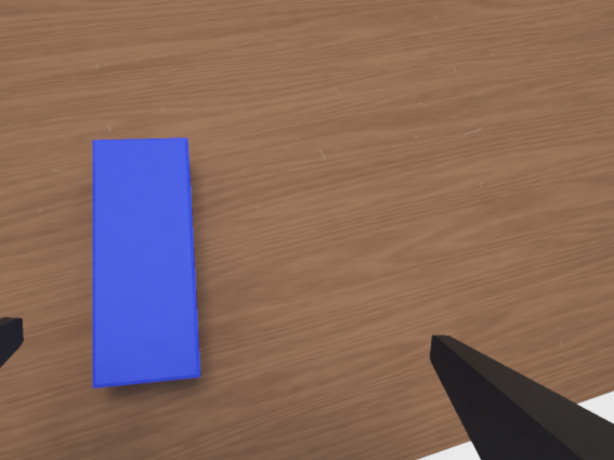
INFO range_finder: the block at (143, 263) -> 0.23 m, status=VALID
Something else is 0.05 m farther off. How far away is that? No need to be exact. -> 0.28 m
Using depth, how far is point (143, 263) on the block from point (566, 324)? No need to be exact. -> about 0.26 m
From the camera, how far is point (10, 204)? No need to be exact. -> about 0.26 m
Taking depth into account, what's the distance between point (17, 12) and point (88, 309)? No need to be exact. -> about 0.19 m
